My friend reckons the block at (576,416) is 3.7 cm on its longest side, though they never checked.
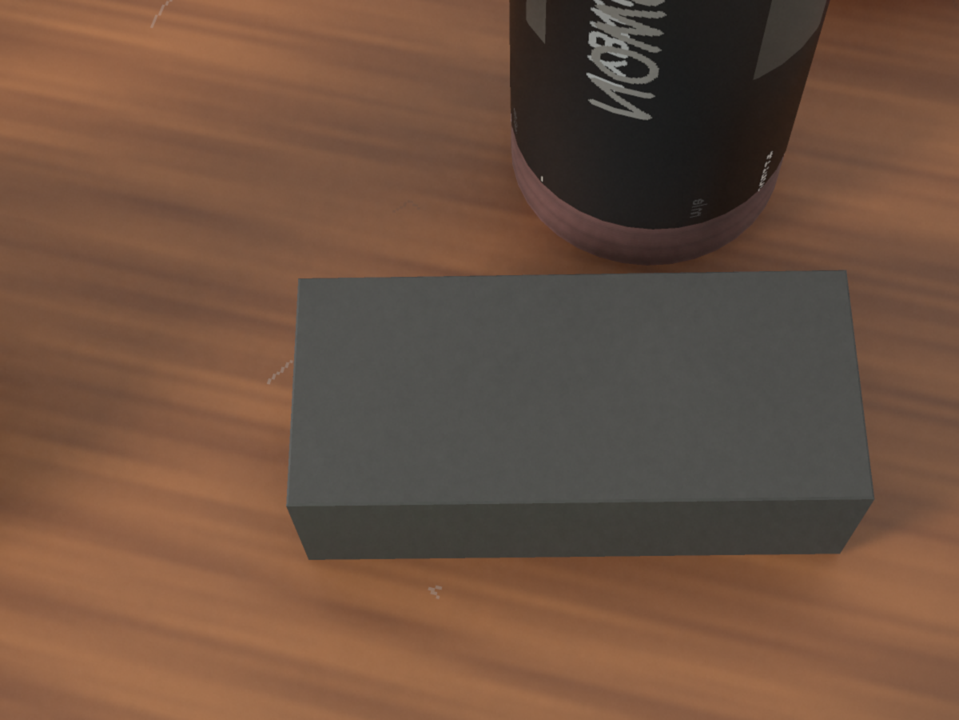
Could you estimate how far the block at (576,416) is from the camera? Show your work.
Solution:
Real span ≈ 10.0 cm
Opposite edges: (291, 418), (863, 411)
Span in pixels = √((863 − 291)² + (418 − 411)²) = 572 px
Focal length ≈ 1500 px
Depth = focal length × real span ÷ span in pixels = 1500 × 10.0 ÷ 572 = 26.2 cm
